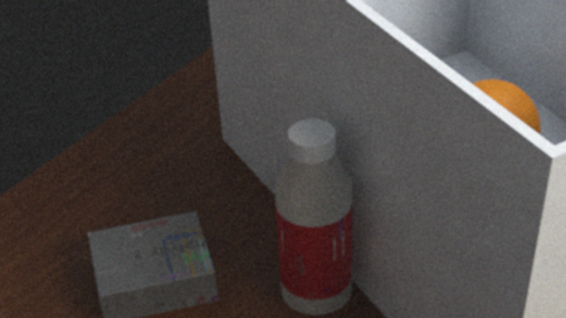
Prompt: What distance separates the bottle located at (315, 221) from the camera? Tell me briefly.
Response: That's 64.2cm.

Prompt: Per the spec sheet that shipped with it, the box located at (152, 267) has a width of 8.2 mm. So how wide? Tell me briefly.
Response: It looks closer to 8.2cm, so I'd double-check that 8.2 mm.

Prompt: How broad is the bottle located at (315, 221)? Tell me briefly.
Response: roughly 4.9cm

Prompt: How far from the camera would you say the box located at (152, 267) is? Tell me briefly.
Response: I'd say 70.6cm.

